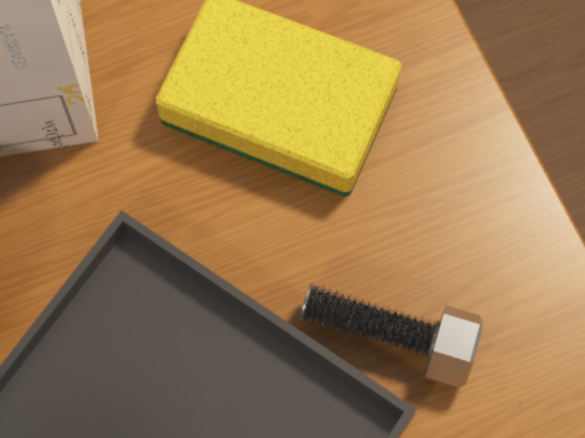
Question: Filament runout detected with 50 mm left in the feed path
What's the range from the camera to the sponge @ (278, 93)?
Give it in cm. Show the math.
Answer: Physical size ≈ 7.1 cm
Endpoints: (250, 158), (303, 26)
Size in the image = √((303 - 250)² + (158 - 26)²) = 142 px
Focal length ≈ 1350 px
Depth = focal length · physical size / size in the image = 1350 · 7.1 / 142 = 67.5 cm
